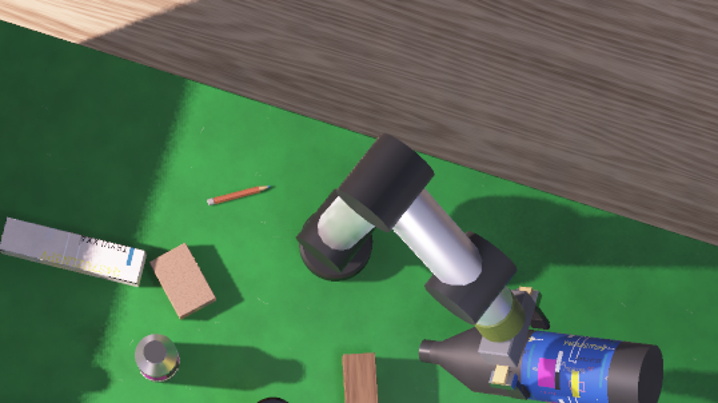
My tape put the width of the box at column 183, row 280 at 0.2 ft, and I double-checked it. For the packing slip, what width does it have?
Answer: 0.2 ft wide.
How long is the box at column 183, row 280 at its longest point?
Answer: 0.3 ft end to end.
